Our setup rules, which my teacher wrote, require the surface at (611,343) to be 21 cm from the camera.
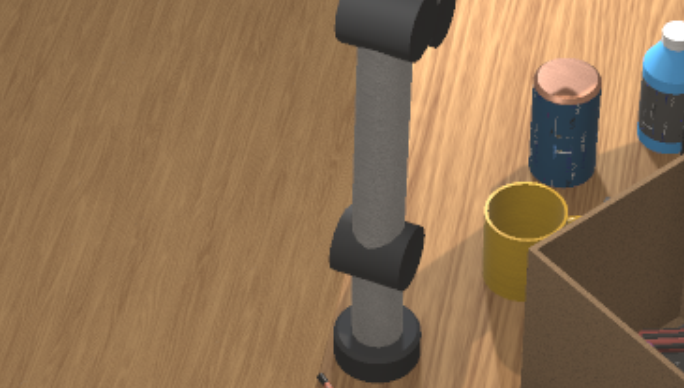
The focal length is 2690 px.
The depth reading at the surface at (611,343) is 227 cm.
